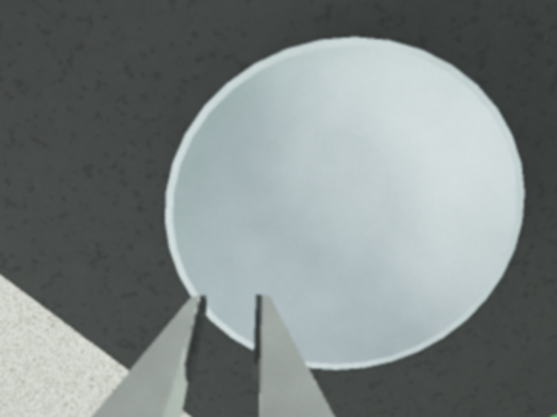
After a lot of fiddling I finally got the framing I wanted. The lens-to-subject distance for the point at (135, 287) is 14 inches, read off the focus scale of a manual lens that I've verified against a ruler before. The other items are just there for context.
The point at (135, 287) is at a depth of 14 inches.
